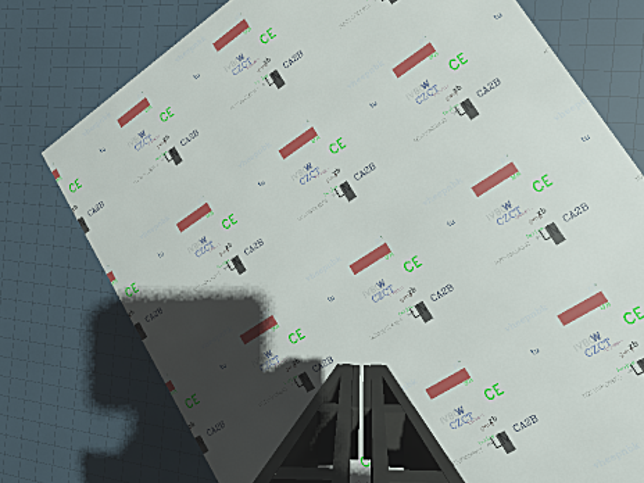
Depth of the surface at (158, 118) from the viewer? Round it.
0.21 m.
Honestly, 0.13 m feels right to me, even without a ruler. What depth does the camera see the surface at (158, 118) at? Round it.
0.21 m.
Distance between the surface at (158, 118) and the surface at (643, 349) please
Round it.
0.22 m.
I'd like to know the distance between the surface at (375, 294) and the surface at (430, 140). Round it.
0.07 m.
